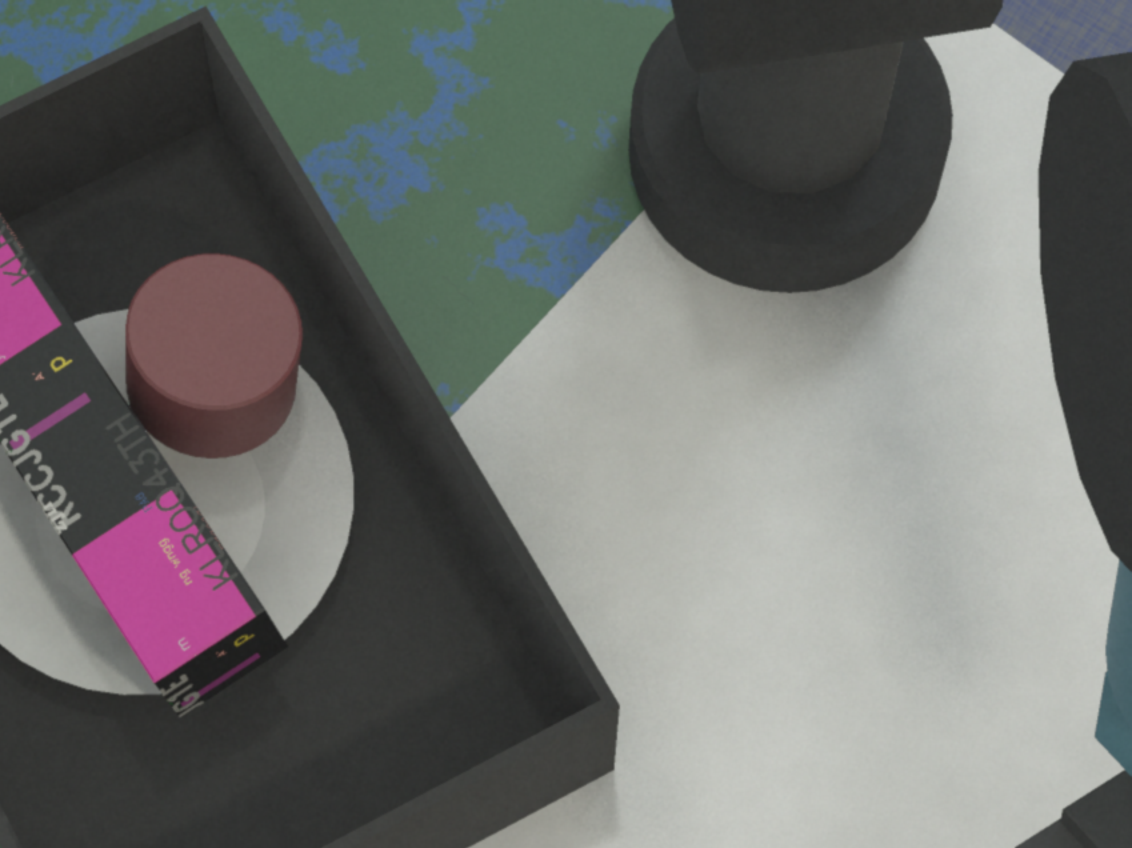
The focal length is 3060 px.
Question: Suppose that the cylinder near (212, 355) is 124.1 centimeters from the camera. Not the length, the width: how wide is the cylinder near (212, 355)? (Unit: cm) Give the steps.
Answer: Depth ≈ 124.1 cm (as stated)
Opposite edges: (126, 356), (299, 356)
Size in the image = 299 − 126 = 173 px
True size = depth × size in the image / focal length = 124.1 × 173 / 3060 = 7.0 cm
